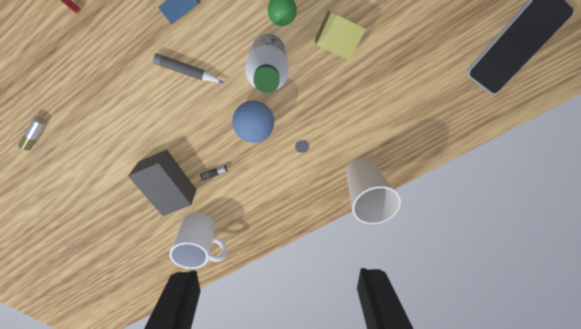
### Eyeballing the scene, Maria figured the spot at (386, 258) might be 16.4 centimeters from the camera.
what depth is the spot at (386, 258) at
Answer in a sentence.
The depth of the spot at (386, 258) is 193.6 centimeters.

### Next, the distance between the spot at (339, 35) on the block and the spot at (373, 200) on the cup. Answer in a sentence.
The distance from the spot at (339, 35) on the block to the spot at (373, 200) on the cup is 28.7 centimeters.

